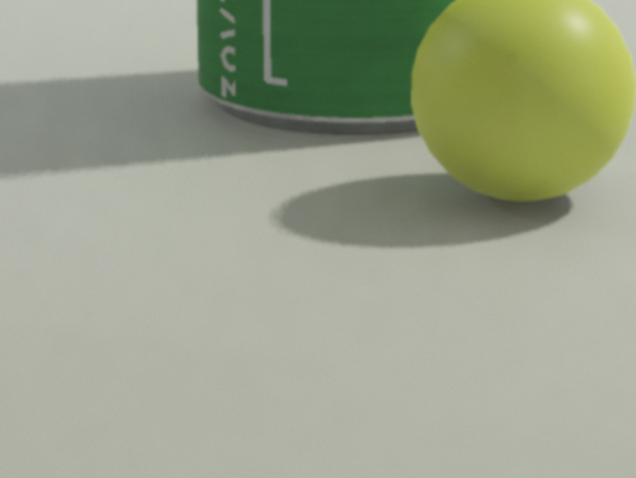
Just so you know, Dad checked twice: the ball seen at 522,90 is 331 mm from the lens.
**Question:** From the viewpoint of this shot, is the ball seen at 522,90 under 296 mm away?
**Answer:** no

